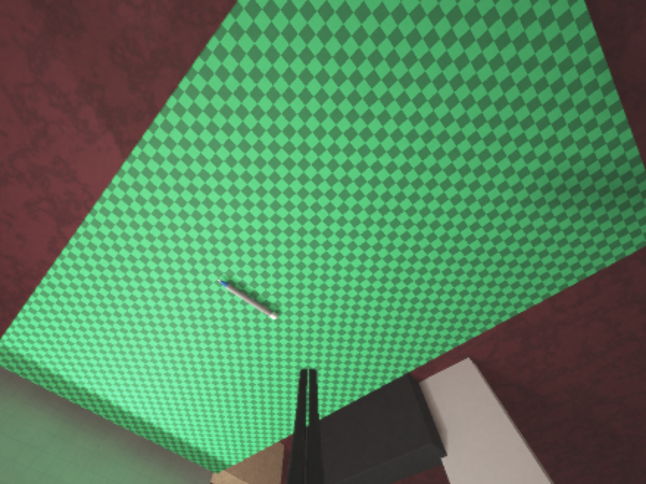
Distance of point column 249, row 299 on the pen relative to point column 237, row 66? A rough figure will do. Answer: 11 inches
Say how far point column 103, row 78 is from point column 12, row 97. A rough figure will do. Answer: 14 inches
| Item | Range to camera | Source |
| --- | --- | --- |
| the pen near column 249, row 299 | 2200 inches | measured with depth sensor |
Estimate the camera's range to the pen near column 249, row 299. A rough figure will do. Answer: 2200 inches can't be right. It looks like about 15 inches.
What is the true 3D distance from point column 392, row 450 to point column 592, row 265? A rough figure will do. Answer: 53 inches
